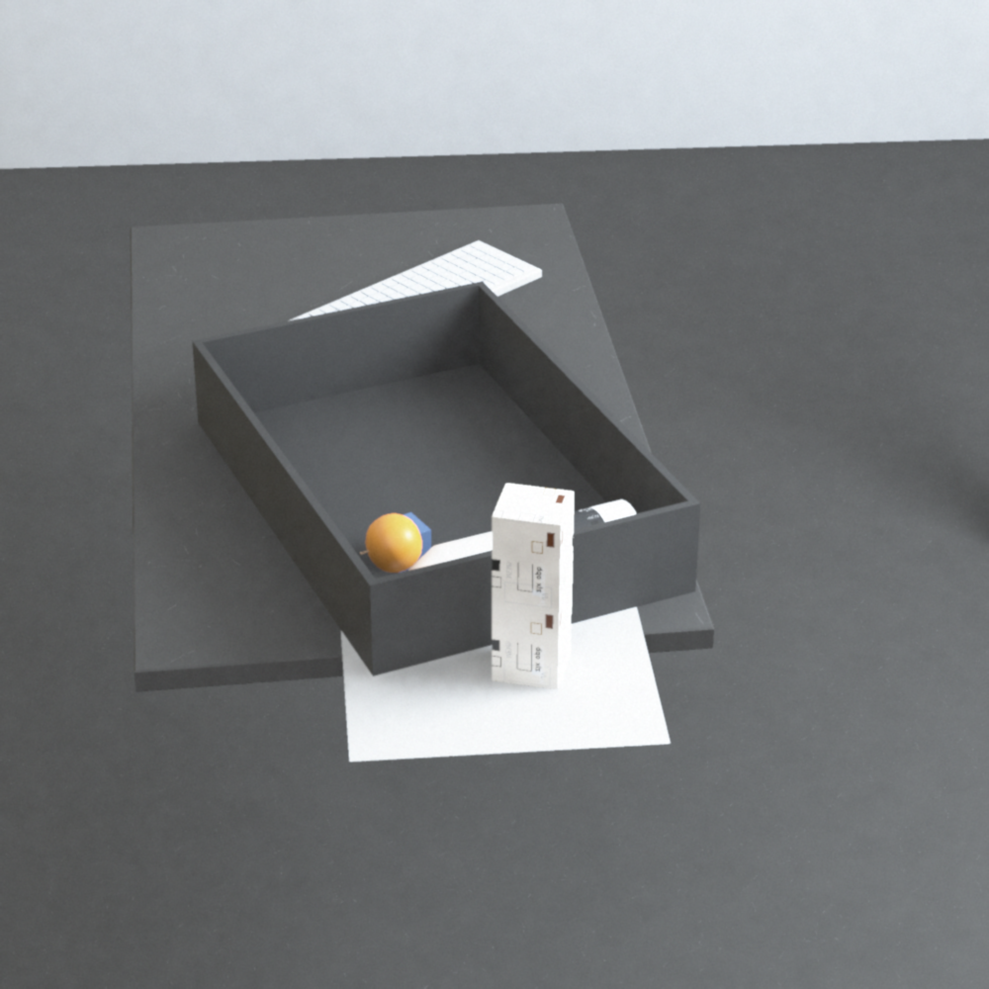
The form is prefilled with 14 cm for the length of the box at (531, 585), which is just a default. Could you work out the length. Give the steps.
Distance ~ 262.8 cm
Opposite edges: (529, 685), (533, 486)
Size in pixels = sqrt((533 - 529)**2 + (685 - 486)**2) = 199 px
Focal length ~ 2450 px
True size = distance * size in pixels / focal length = 262.8 * 199 / 2450 = 21.3 cm
